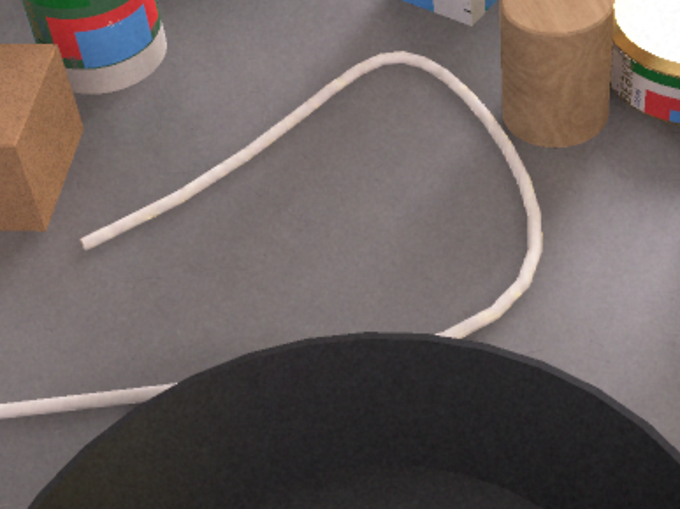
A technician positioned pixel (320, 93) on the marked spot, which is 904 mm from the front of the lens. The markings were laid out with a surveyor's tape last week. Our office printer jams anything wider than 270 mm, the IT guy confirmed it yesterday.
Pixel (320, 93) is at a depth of 904 mm.
